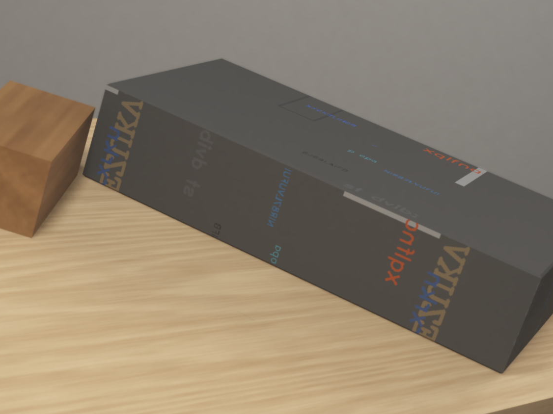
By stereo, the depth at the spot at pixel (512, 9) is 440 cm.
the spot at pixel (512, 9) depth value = 440 cm
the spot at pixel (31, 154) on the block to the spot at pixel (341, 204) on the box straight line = 10 cm
